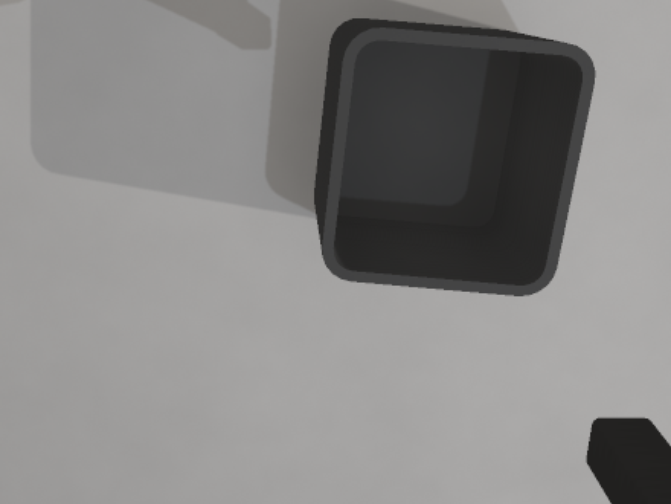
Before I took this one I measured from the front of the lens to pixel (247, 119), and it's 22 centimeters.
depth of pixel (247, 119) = 22 centimeters
